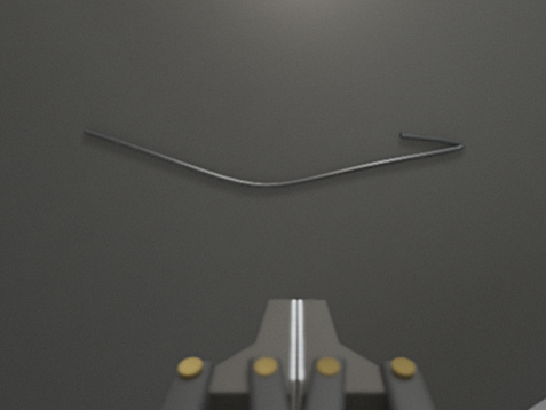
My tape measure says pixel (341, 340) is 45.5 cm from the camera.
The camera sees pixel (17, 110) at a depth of 39.9 cm.
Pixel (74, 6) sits 37.1 cm from the camera.
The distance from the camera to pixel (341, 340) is 45.5 cm.
